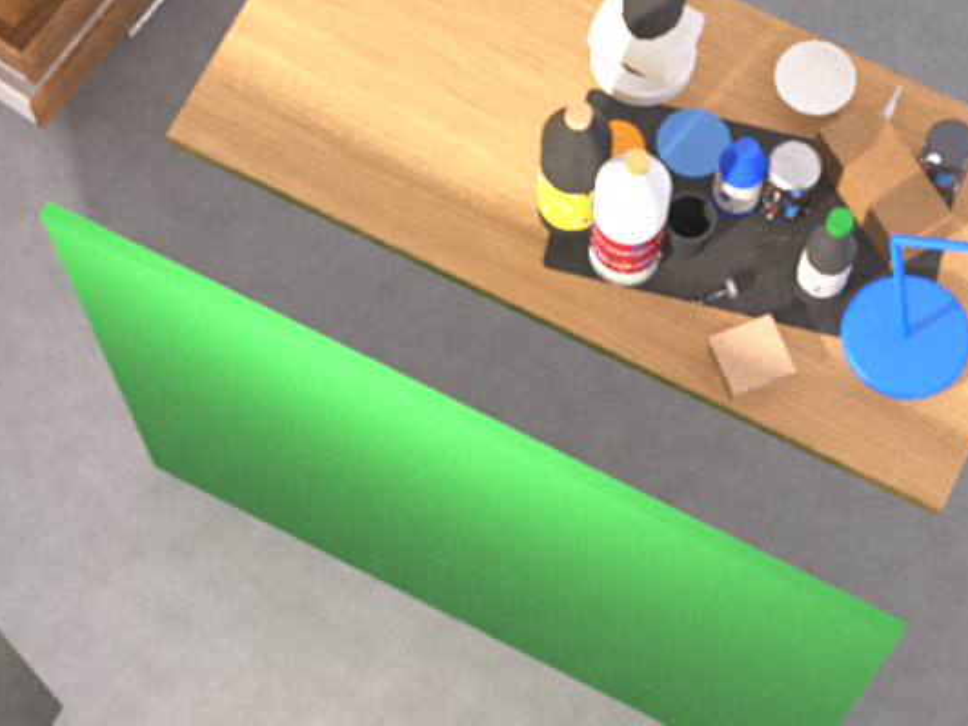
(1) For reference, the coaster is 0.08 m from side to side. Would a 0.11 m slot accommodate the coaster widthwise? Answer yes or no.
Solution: Yes
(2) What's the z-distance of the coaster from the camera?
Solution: Approx. 3.19 m
